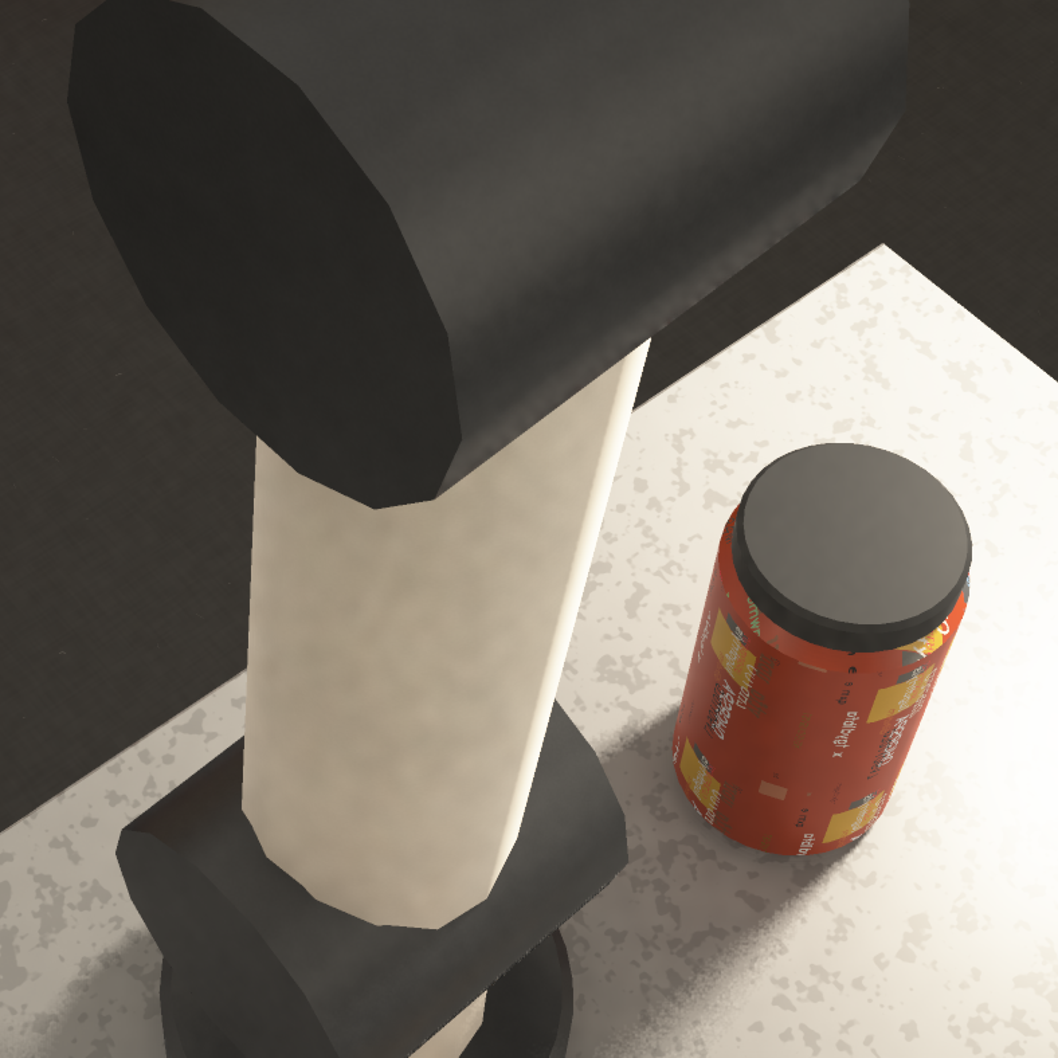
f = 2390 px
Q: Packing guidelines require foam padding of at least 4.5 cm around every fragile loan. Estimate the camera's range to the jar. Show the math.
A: Actual size ≈ 7.7 cm
Endpoints: (701, 620), (937, 678)
Size in the image = √((937 − 701)² + (678 − 620)²) = 243 px
Distance from the camera = focal length × actual size / size in the image = 2390 × 7.7 / 243 = 75.7 cm
